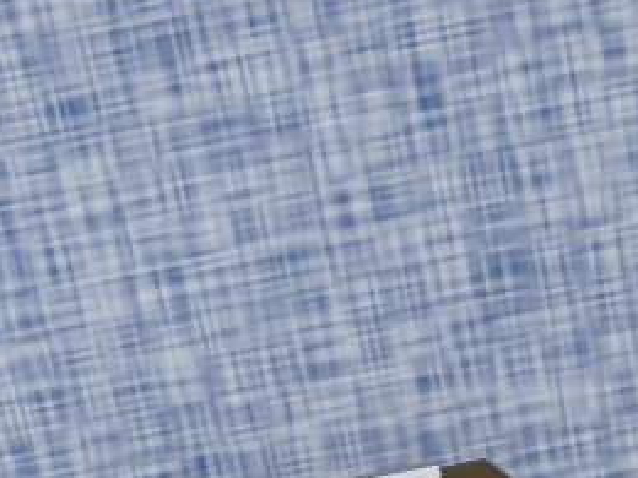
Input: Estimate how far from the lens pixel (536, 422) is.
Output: Depth: 143 millimetres.
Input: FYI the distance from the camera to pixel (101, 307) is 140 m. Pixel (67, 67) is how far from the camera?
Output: 136 millimetres or so.
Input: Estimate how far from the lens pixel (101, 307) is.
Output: It looks closer to 140 millimetres, so I'd double-check that 140 m.
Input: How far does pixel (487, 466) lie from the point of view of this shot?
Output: Approximately 131 millimetres.
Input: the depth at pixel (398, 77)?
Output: The depth is 136 millimetres.
